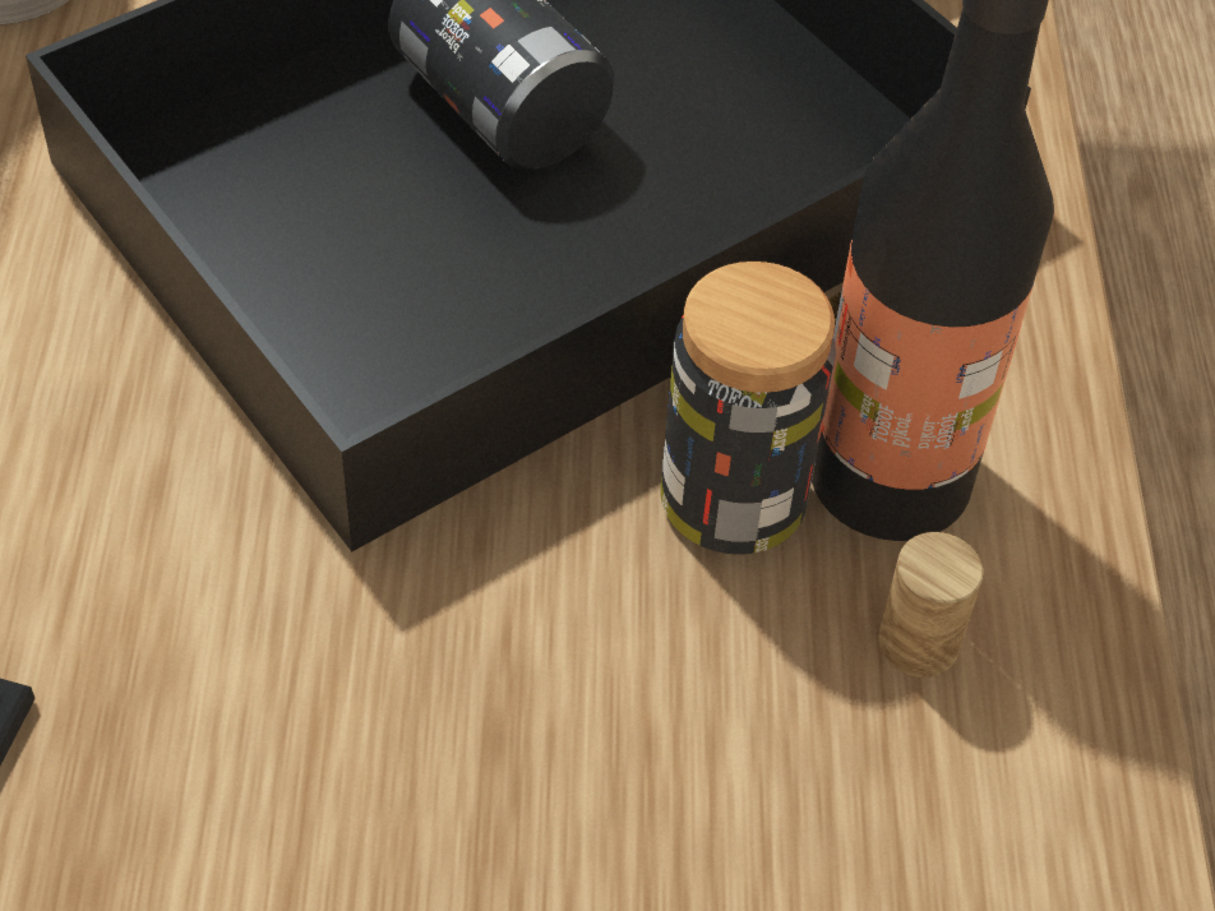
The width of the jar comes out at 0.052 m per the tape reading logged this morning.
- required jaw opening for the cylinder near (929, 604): 0.027 m
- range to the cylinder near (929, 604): 0.683 m
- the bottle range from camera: 0.643 m
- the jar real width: 0.052 m
